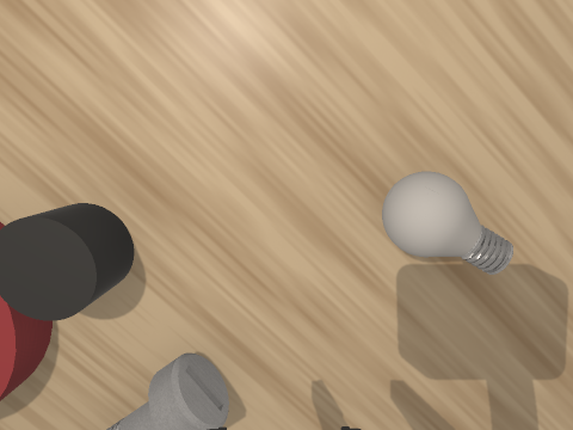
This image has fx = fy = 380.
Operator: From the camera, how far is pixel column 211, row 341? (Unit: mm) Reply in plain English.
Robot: Estimated at 196mm.
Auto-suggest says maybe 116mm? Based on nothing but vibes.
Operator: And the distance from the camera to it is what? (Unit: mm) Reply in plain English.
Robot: Its depth is about 196mm.
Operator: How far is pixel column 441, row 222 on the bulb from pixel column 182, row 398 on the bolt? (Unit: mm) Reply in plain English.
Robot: My estimate is 130mm.
